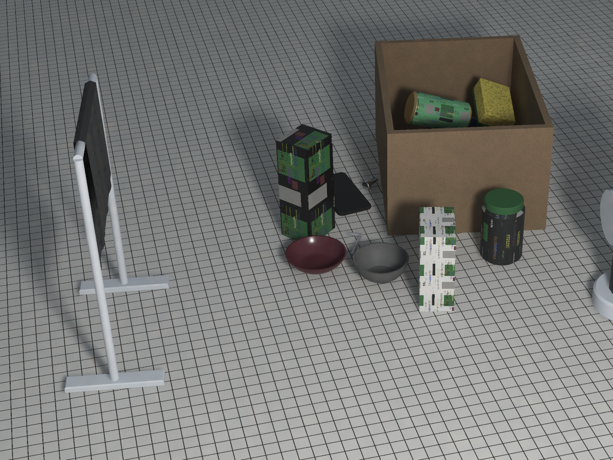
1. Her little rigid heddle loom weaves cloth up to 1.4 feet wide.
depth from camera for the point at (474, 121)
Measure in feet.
8 feet
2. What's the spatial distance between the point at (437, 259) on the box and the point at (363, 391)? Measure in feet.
0.9 feet
